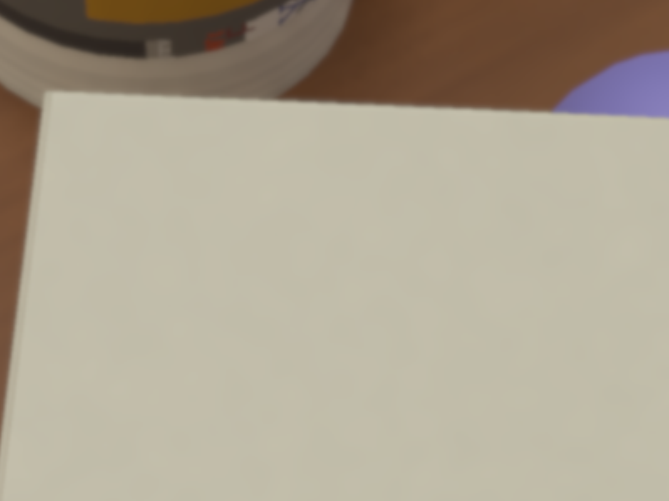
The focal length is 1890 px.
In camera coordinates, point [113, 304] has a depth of 15.4cm.
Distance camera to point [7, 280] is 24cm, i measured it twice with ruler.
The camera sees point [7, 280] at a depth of 24cm.
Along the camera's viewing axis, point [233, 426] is 15cm out.
